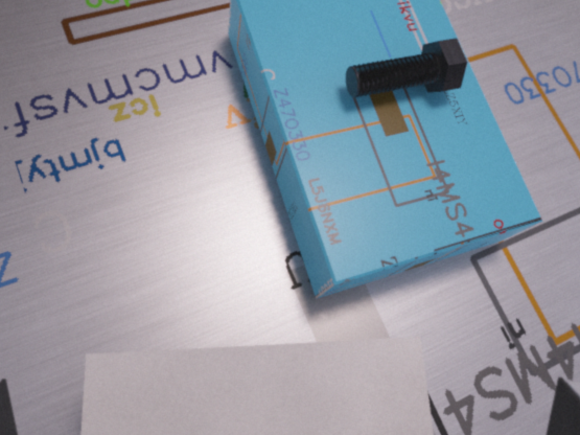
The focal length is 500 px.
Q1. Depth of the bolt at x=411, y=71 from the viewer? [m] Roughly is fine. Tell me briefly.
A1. The depth is 0.16 m.

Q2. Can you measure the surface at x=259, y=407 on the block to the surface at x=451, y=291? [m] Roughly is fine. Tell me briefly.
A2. It comes to 0.09 m.

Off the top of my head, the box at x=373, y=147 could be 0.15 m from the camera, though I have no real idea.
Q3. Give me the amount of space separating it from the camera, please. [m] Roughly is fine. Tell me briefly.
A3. 0.16 m from the camera.

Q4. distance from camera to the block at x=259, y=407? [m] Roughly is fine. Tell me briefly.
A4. 0.12 m, roughly.

